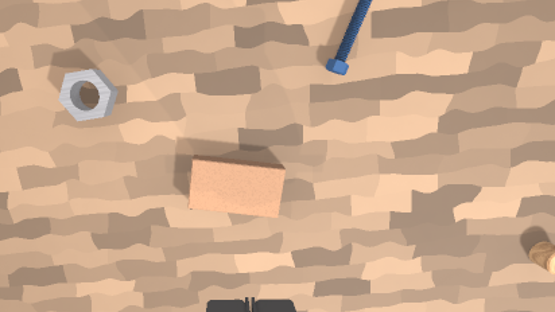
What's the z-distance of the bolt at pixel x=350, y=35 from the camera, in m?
roughly 0.3 meters
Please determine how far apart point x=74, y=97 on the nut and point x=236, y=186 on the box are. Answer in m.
roughly 0.155 meters
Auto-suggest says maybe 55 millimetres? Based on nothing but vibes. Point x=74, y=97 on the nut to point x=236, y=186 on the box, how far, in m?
roughly 0.155 meters
